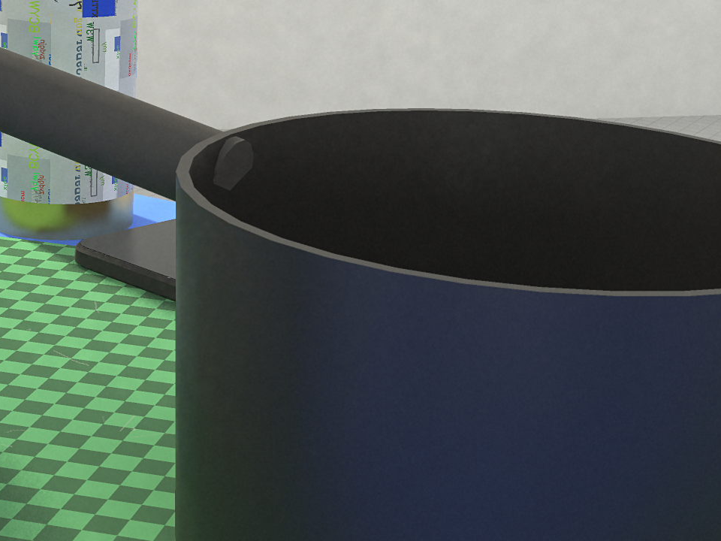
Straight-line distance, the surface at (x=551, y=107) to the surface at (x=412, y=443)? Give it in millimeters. 4035
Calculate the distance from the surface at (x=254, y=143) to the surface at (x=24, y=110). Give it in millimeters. 62
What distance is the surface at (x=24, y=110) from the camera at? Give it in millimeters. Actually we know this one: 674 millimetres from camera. 674
